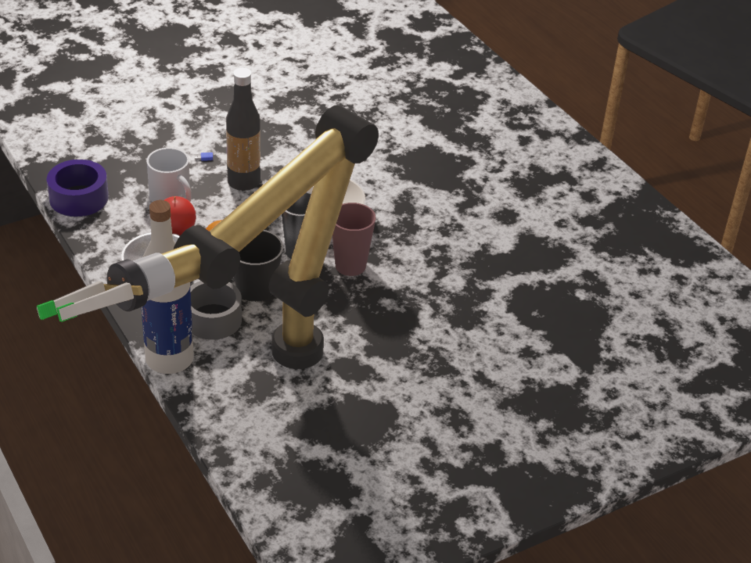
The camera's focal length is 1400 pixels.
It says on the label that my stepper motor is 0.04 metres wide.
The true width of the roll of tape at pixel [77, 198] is 0.1 metres.
